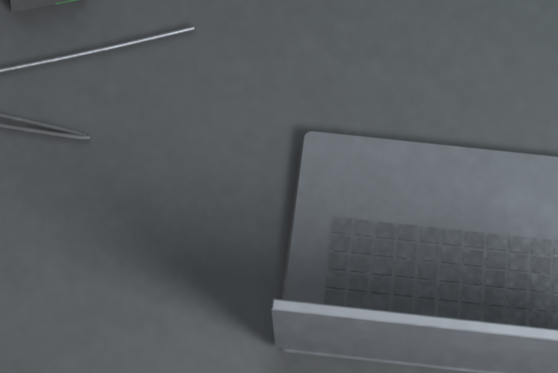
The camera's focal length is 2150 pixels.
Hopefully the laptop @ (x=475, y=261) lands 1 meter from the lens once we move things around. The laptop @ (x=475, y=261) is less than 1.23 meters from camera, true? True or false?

False

